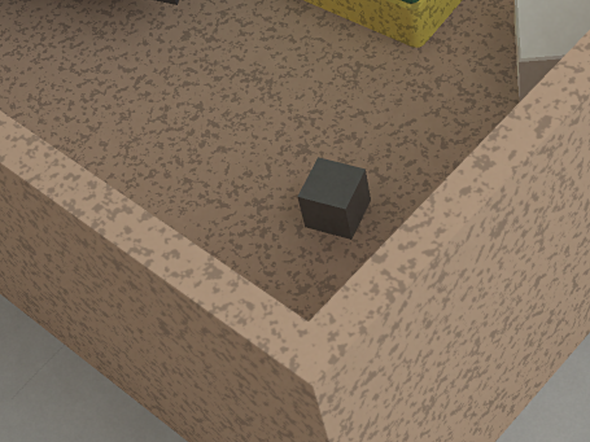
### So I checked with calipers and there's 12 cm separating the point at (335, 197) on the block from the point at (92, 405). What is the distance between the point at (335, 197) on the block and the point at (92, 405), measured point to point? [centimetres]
Measured in 3D, the distance from the point at (335, 197) on the block to the point at (92, 405) is 12 cm.

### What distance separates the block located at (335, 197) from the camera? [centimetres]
The block located at (335, 197) sits 51 cm from the camera.

